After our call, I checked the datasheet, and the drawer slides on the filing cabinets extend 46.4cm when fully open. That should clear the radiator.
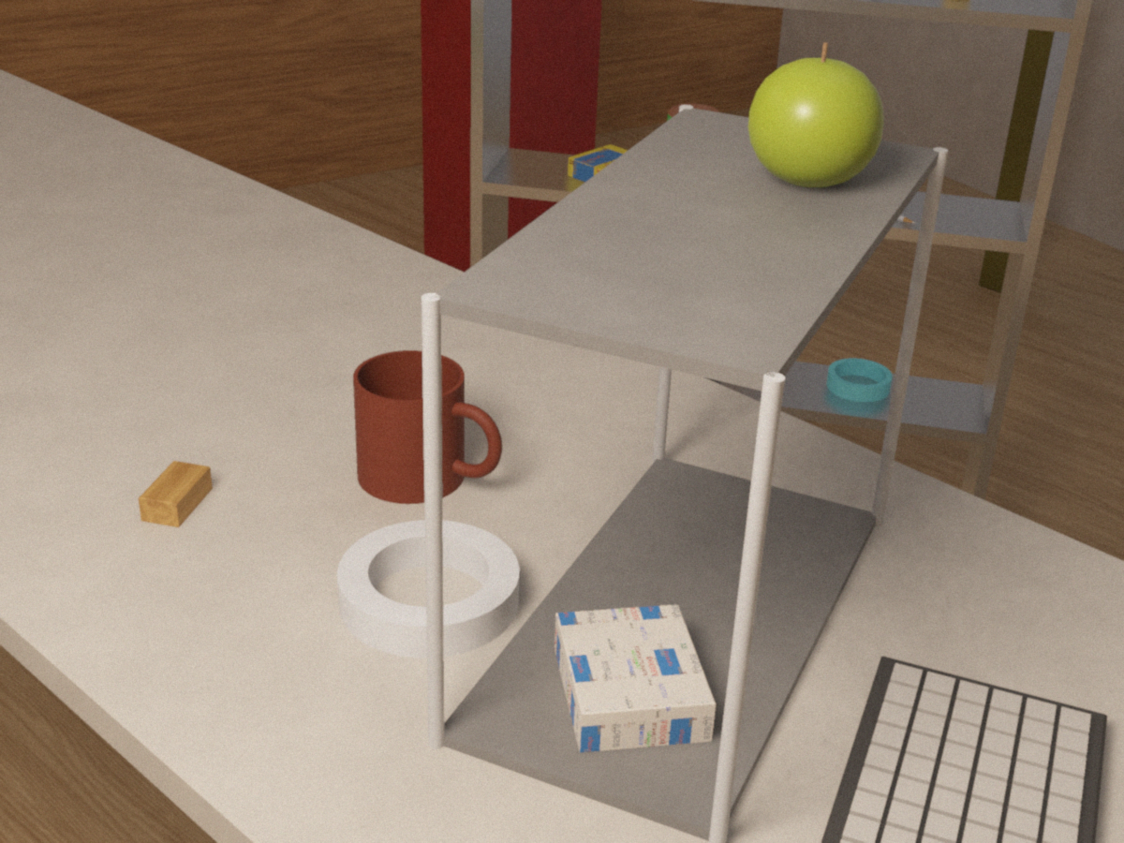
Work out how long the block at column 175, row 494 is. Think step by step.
Depth ~ 98.4 cm
Opposite edges: (150, 522), (200, 464)
Size in pixels = sqrt((200 - 150)**2 + (522 - 464)**2) = 77 px
Focal length ~ 1430 px
True size = depth * size in pixels / focal length = 98.4 * 77 / 1430 = 5.3 cm
